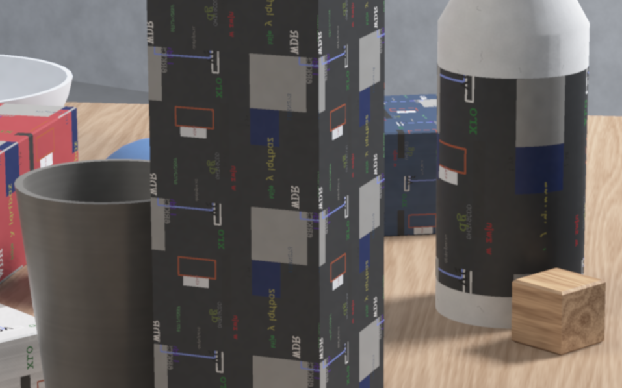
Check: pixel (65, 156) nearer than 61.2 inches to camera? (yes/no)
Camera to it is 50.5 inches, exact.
yes
